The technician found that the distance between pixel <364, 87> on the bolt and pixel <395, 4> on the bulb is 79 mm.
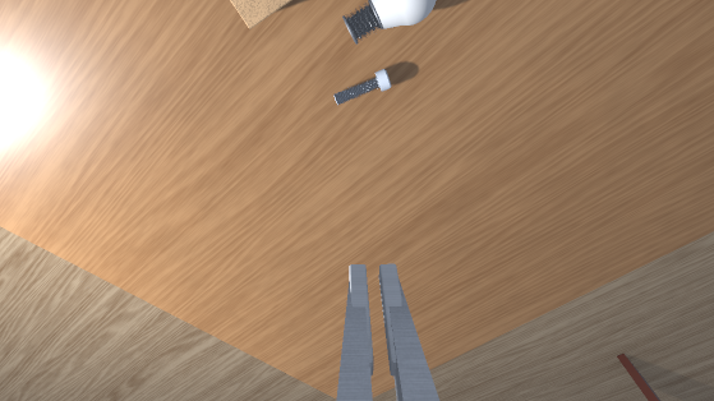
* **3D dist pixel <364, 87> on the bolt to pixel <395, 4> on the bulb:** 79 mm
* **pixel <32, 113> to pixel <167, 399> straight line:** 1891 mm
